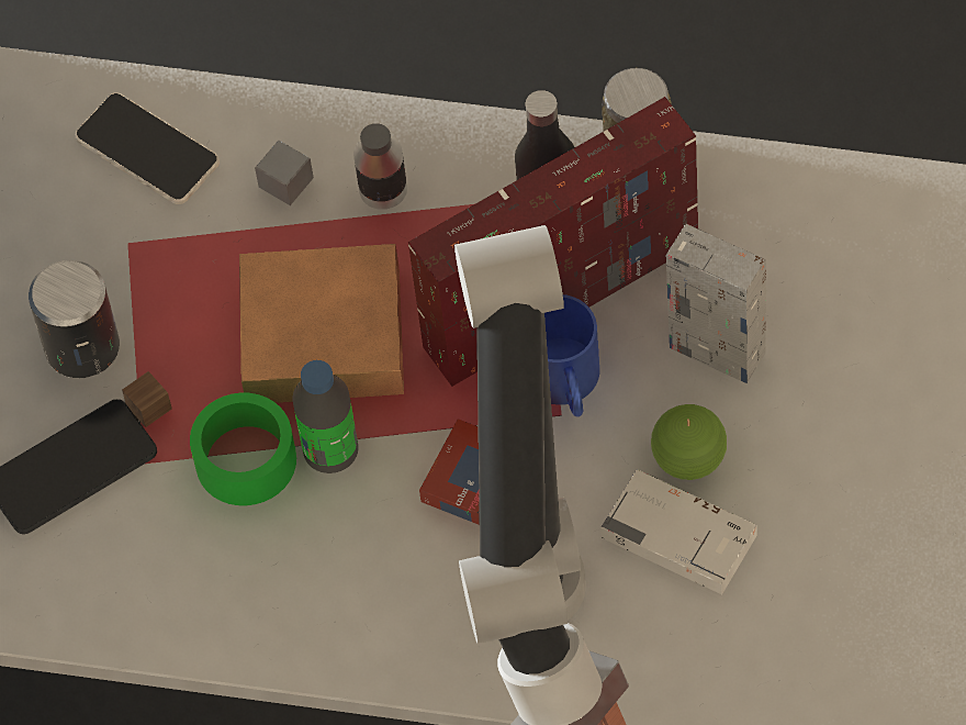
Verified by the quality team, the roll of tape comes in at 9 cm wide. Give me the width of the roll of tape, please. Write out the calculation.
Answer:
Physical size ≈ 9.0 cm (your figure)
Answer: 9.0 cm
